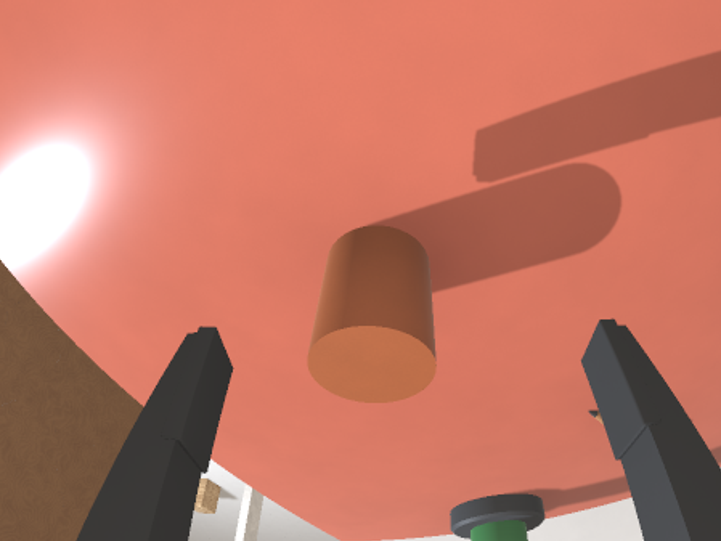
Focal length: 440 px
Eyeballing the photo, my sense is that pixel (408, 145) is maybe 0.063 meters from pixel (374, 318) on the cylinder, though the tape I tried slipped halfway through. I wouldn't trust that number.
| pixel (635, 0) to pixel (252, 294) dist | 0.183 meters. |
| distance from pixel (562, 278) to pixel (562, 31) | 0.101 meters. |
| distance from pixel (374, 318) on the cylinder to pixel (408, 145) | 0.057 meters. |
